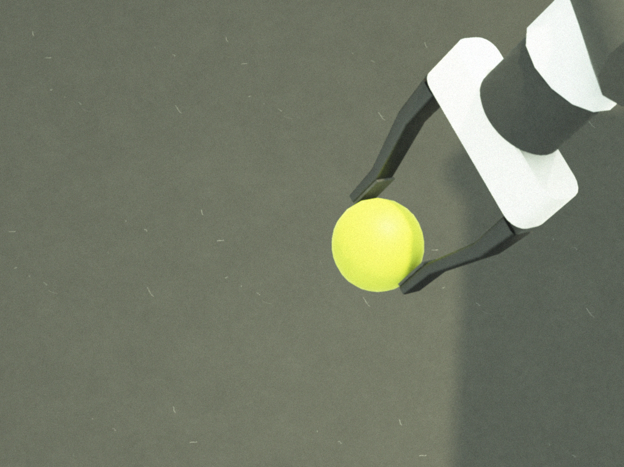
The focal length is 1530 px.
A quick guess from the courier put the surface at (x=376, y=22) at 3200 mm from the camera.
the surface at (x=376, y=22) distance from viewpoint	2418 mm.
